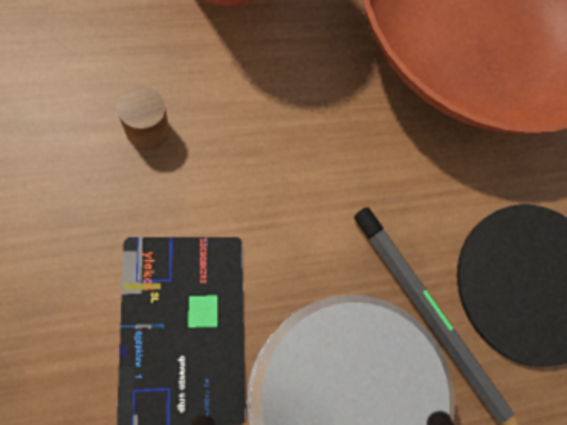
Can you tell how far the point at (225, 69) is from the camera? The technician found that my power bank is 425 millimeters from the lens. roughly 285 millimeters
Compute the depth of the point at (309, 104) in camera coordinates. roughly 284 millimeters
